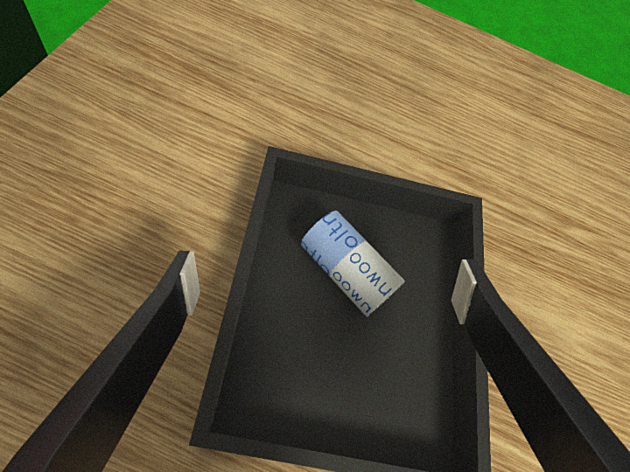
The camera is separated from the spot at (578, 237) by 27cm.
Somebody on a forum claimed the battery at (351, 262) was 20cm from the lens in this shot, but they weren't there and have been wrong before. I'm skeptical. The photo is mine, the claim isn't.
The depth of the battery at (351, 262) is 21cm.
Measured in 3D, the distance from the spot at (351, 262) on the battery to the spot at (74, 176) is 15cm.
